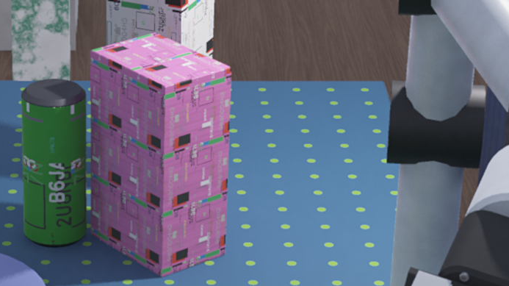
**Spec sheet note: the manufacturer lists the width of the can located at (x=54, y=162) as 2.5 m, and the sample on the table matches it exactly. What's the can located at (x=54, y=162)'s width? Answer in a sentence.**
About 0.05 m, going by the photo. Is 2.5 m a typo?

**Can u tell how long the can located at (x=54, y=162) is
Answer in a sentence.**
It measures roughly 0.14 m.

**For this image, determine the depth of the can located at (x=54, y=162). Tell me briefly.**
Around 1.6 m.

